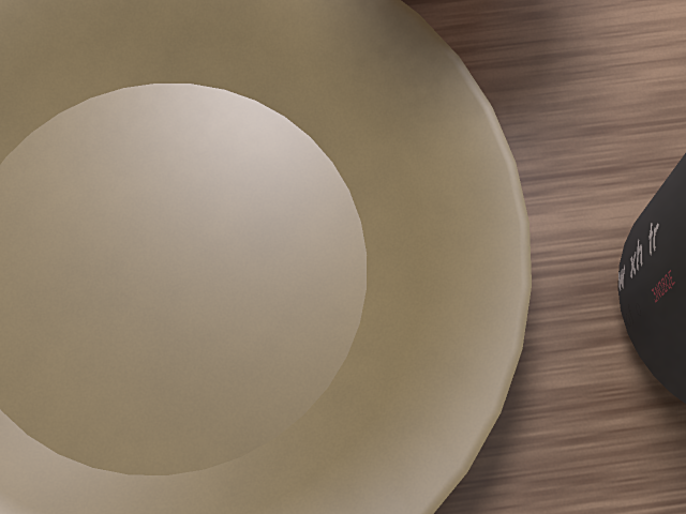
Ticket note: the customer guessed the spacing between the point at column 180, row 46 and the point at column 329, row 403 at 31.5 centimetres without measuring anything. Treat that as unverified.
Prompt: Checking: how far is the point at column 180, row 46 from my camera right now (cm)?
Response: 35.8

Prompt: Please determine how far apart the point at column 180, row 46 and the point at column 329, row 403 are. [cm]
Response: 12.1

